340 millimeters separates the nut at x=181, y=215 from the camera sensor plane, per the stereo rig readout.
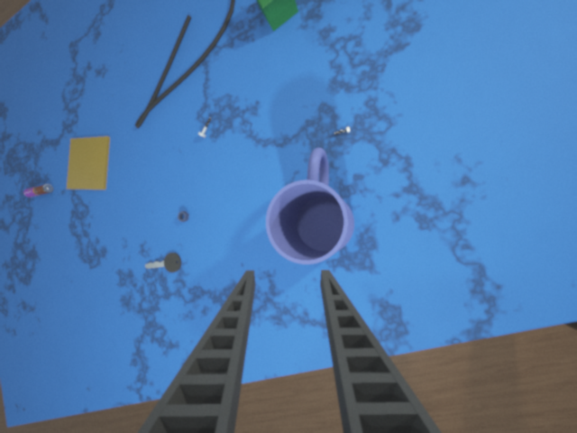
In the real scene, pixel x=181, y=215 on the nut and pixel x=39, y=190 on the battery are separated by 274 millimeters, point to point.
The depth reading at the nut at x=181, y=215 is 340 millimeters.
